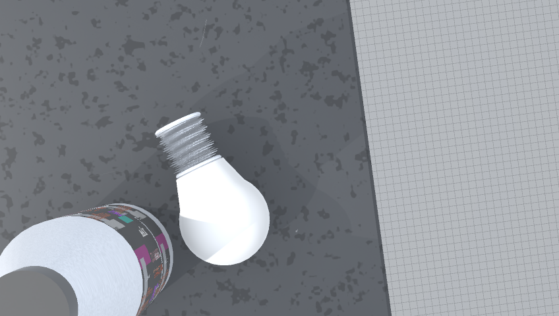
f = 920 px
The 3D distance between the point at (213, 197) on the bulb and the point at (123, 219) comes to 4.9 centimetres.
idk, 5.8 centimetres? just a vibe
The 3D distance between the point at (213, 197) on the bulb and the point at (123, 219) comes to 4.9 centimetres.
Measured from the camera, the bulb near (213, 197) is 44.4 centimetres away.
